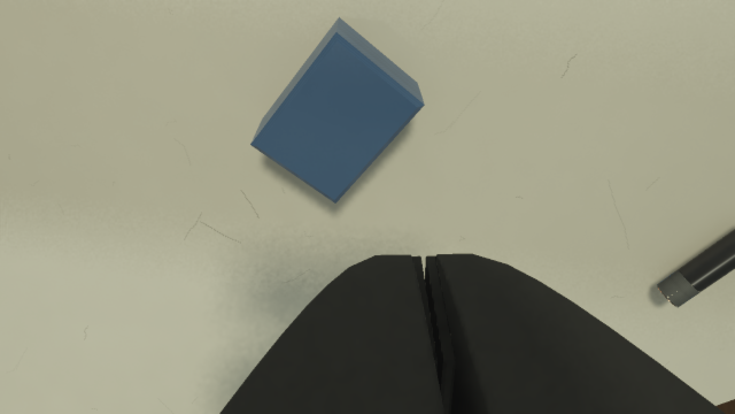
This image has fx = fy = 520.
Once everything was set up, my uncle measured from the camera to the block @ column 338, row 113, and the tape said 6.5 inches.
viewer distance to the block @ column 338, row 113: 6.5 inches
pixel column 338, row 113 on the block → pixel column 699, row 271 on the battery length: 6.7 inches
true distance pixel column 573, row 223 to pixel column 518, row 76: 2.8 inches
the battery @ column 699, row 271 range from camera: 8.7 inches
